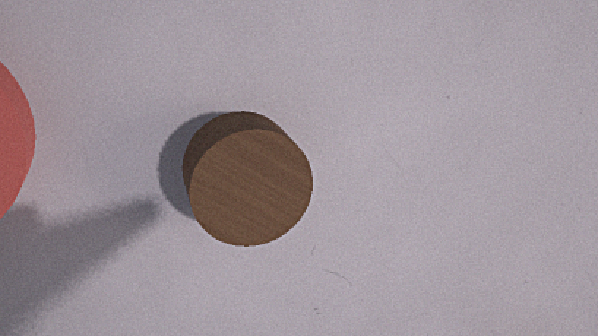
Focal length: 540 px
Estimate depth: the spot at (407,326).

around 257 millimetres

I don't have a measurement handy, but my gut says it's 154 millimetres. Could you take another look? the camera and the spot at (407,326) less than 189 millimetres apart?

no

